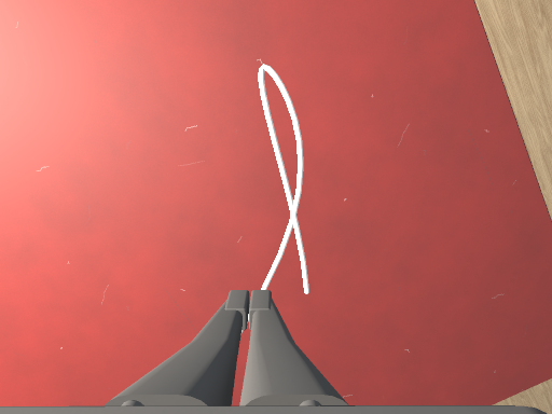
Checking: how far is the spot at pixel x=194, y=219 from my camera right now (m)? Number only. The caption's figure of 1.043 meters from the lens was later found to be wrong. 0.224
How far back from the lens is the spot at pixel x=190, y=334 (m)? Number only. 0.243
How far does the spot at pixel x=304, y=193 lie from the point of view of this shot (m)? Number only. 0.222
